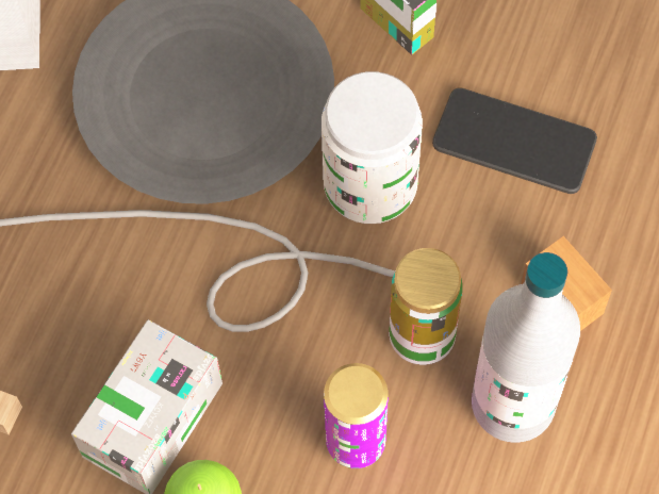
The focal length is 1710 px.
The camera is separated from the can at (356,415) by 4.6 ft.
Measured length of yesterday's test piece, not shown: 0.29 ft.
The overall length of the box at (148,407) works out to 0.4 ft.
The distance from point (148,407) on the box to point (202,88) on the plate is 1.2 ft.
